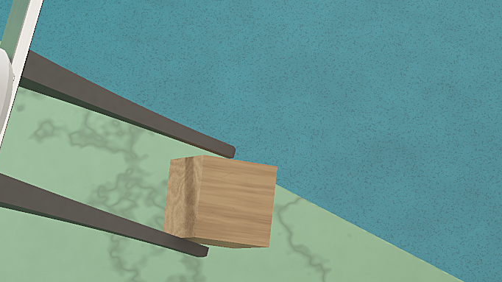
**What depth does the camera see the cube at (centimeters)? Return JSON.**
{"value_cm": 86.2}

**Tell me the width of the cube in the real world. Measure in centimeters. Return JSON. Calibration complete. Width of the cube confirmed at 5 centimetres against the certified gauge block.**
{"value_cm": 5}

